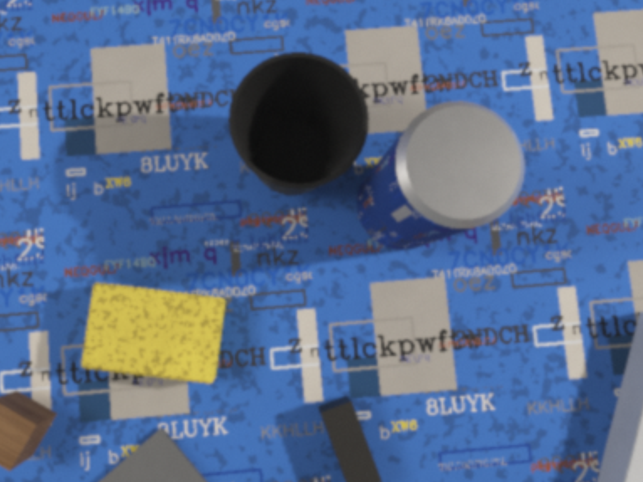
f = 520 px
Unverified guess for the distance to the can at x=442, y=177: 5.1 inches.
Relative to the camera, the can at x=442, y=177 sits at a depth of 10.5 inches.
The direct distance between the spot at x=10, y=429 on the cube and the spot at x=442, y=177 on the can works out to 11.9 inches.
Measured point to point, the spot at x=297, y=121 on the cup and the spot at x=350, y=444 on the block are 9 inches apart.
